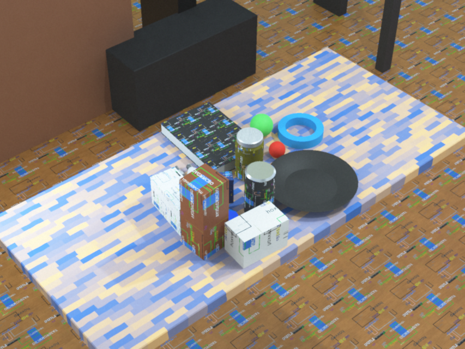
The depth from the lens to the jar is 1.84 m.
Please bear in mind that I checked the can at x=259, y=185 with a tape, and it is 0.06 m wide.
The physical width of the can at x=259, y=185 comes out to 0.06 m.
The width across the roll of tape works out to 0.1 m.
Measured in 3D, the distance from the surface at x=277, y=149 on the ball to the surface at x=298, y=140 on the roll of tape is 0.07 m.
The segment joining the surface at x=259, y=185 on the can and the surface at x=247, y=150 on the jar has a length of 0.12 m.
